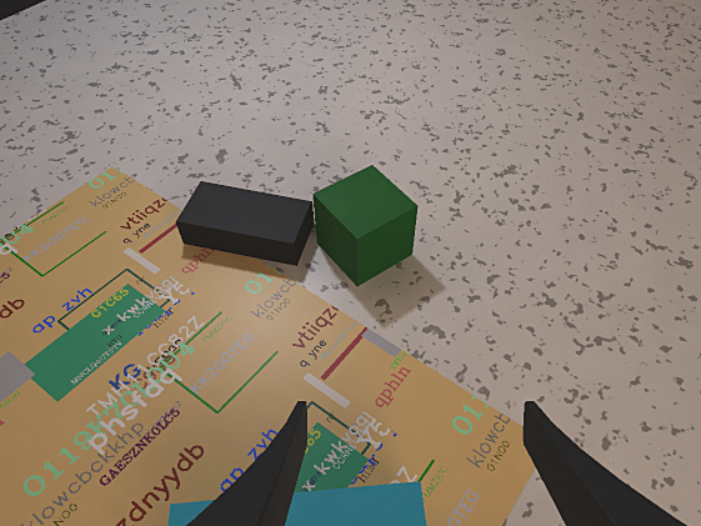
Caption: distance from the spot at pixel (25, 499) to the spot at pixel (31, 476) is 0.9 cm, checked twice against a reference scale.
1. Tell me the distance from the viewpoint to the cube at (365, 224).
27.6 cm.
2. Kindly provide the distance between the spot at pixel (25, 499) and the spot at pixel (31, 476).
0.9 cm.
